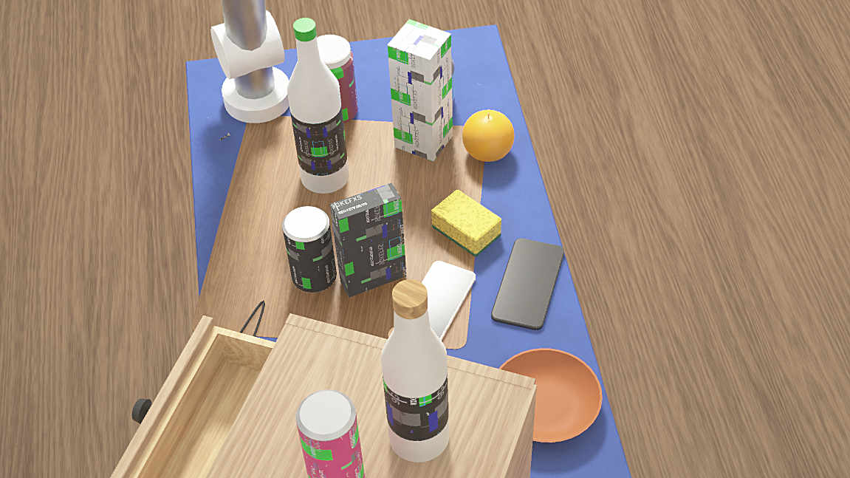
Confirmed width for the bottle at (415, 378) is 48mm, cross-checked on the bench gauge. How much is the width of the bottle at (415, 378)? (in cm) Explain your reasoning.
Actual size ≈ 4.8 cm (from the question)
Answer: 4.8 cm
